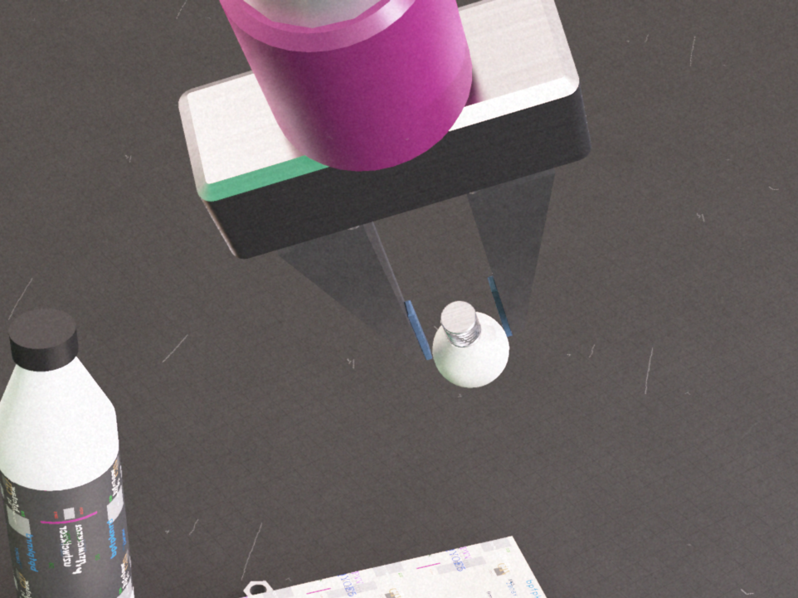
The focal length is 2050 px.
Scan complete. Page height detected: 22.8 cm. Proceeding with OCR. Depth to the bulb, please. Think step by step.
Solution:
True span ≈ 2.5 cm
Endpoints: (438, 329), (503, 369)
Span in the image = √((503 − 438)² + (369 − 329)²) = 76 px
Depth = focal length × true span ÷ span in the image = 2050 × 2.5 ÷ 76 = 67.4 cm
